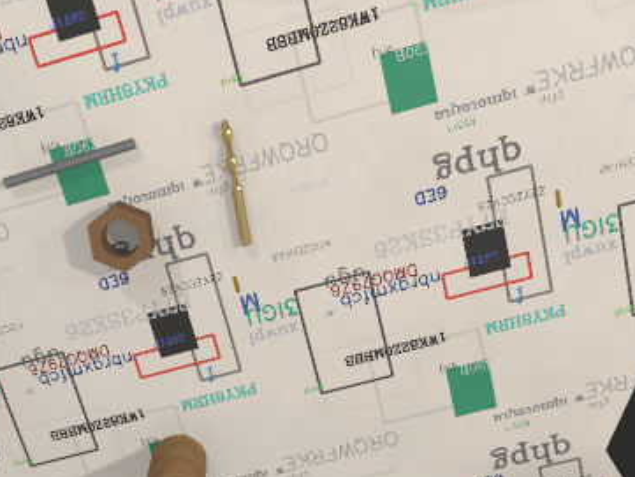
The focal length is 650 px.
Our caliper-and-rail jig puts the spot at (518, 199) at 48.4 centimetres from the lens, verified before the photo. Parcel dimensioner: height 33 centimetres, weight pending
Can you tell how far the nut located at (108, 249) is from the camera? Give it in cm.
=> around 43.5 centimetres
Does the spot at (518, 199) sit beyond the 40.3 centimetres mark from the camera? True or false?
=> true
